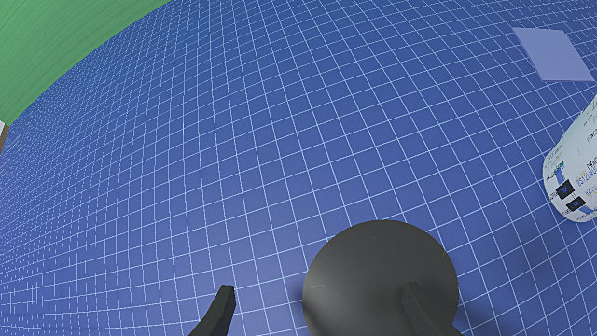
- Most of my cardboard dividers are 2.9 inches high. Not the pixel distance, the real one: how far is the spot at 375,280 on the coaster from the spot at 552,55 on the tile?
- 11.1 inches.
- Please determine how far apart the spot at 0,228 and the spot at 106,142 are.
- 14.3 inches.
